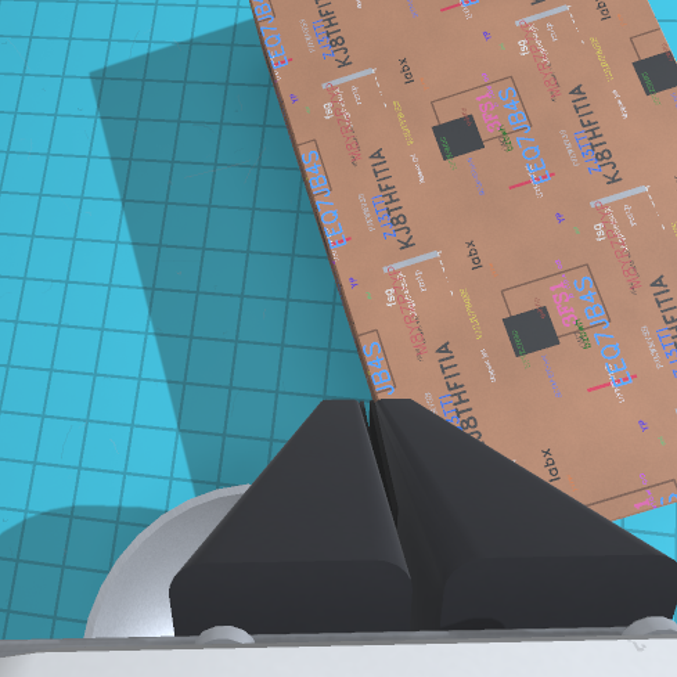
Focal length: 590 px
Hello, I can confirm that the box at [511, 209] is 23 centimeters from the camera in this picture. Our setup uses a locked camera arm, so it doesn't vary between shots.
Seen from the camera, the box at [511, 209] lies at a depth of 23 centimeters.
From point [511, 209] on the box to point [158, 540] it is 18.6 centimeters.
